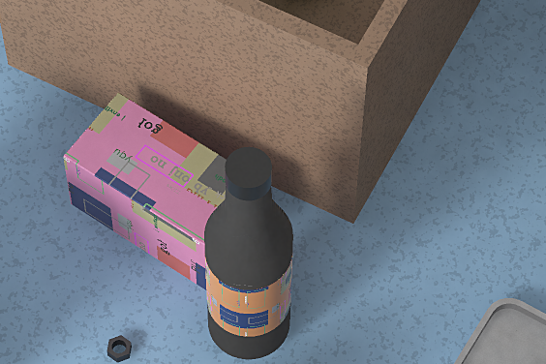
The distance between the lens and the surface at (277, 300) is 5 feet.
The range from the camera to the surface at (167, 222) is 5 feet.
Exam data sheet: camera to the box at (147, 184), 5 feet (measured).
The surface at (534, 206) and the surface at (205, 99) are 1 foot apart.
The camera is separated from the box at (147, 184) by 5 feet.
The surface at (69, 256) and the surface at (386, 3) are 1 foot apart.
